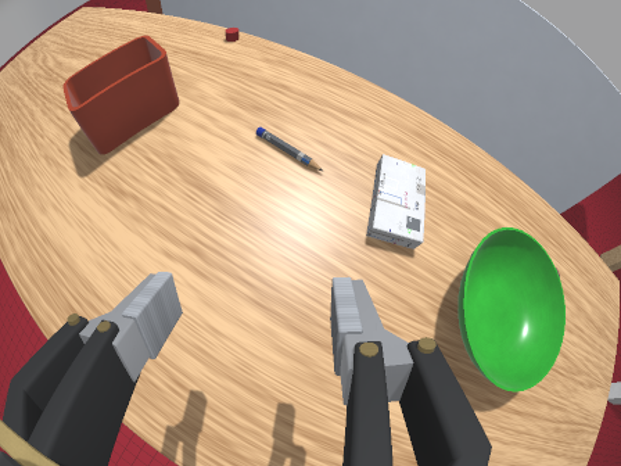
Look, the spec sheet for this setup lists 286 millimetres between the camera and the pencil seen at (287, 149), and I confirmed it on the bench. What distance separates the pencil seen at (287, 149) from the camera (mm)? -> 286 millimetres
